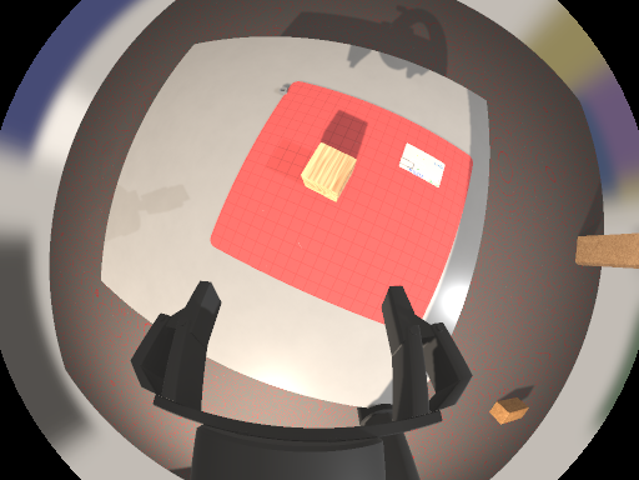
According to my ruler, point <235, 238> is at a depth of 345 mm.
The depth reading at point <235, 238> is 345 mm.
